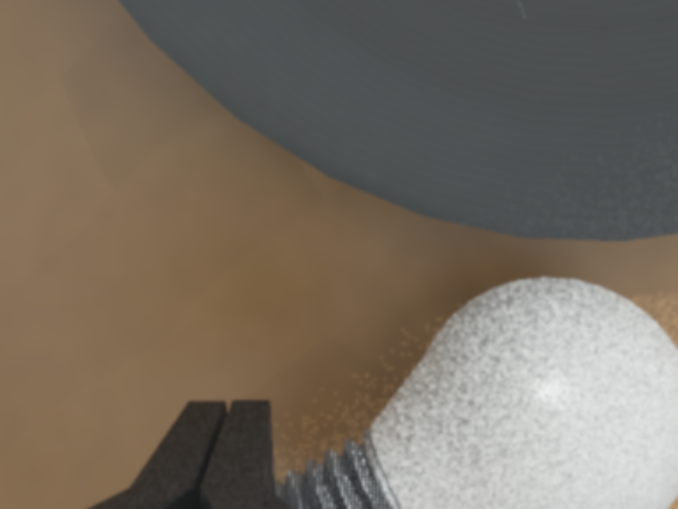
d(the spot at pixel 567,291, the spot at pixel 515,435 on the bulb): 2.7 cm
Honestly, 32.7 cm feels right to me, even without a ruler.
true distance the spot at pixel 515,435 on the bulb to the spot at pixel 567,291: 2.7 cm
